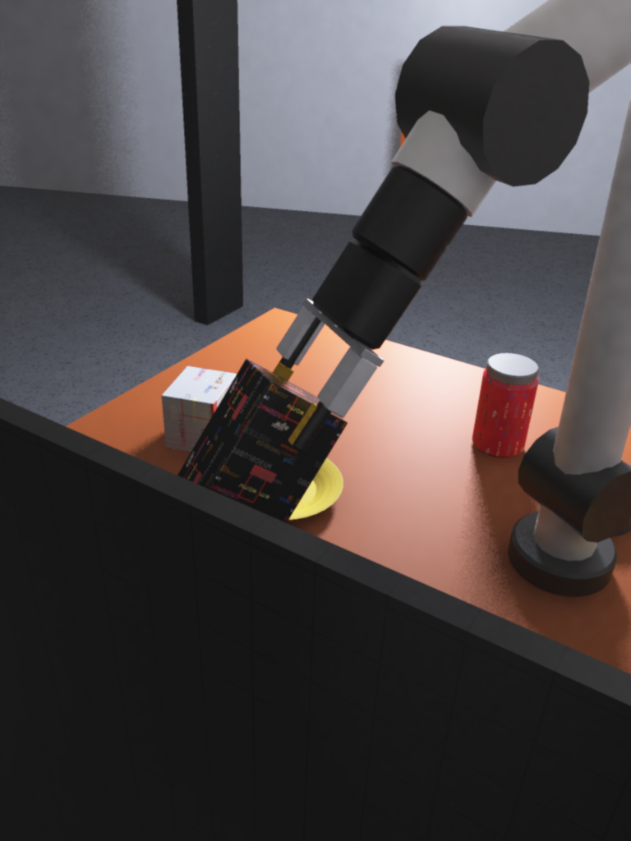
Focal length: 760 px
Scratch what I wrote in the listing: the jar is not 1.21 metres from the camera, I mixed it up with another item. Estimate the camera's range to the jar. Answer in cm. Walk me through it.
Real span ≈ 14.8 cm
Opposite edges: (495, 456), (515, 354)
Span in the image = √((515 - 495)² + (456 - 354)²) = 104 px
Depth = focal length × real span / span in the image = 760 × 14.8 / 104 = 108.2 cm
